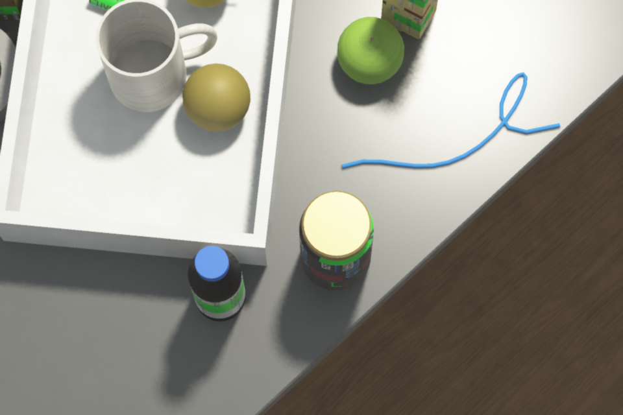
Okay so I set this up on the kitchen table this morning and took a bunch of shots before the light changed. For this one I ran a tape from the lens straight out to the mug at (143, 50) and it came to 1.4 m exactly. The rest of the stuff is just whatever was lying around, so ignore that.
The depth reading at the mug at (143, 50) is 1.4 m.
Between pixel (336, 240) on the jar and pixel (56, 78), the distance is 0.3 m.
